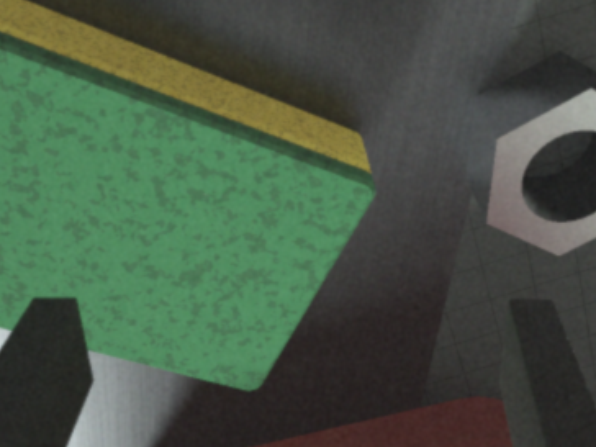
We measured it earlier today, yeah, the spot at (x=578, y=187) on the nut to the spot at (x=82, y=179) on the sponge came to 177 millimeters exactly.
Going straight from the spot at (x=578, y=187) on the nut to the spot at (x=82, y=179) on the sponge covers 177 millimeters.
